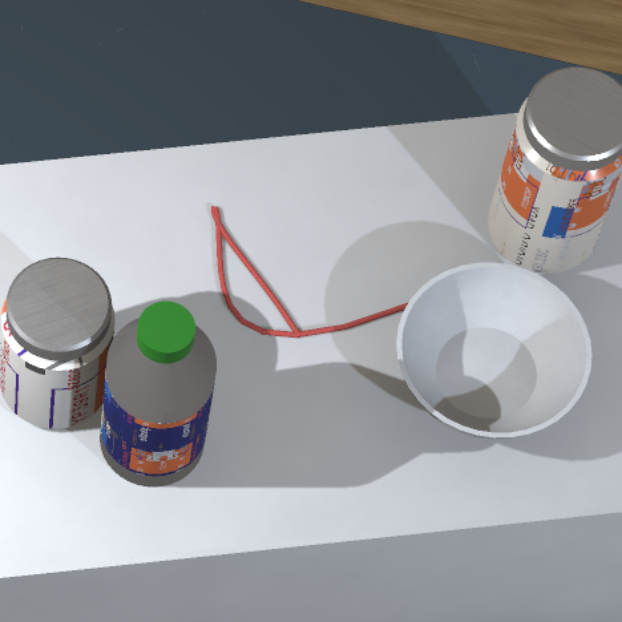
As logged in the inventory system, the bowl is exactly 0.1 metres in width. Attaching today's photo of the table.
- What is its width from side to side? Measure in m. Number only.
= 0.1
